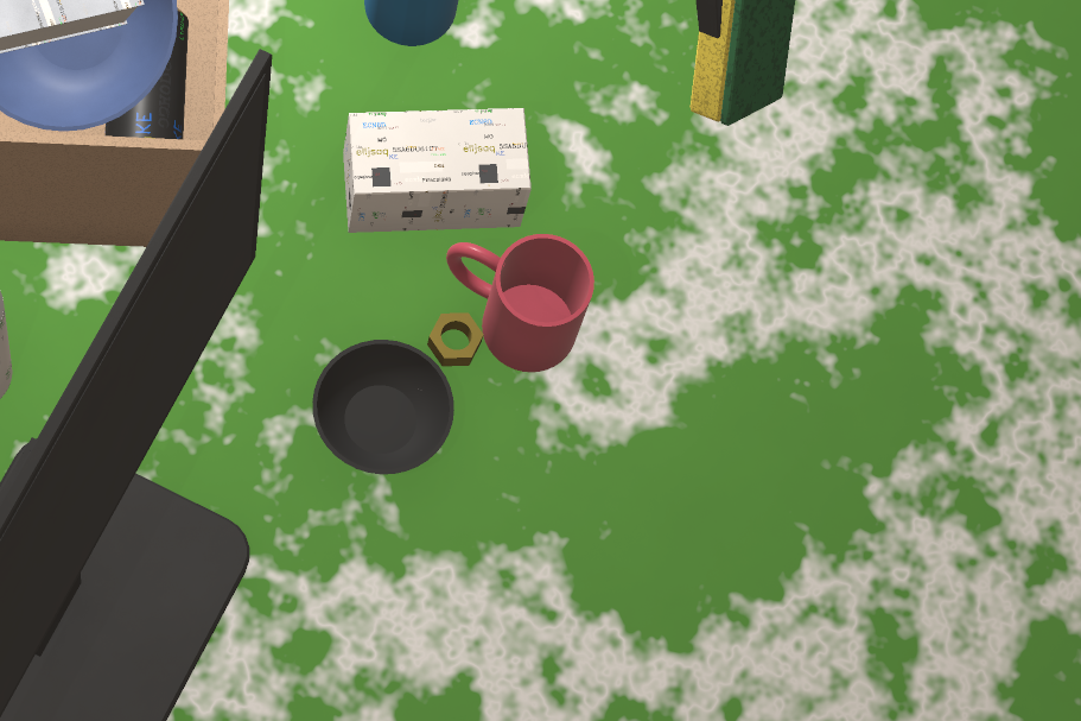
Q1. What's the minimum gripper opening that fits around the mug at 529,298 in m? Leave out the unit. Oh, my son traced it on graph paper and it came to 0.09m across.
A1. 0.09

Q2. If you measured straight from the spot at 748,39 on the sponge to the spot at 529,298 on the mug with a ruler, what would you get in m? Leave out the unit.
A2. 0.44

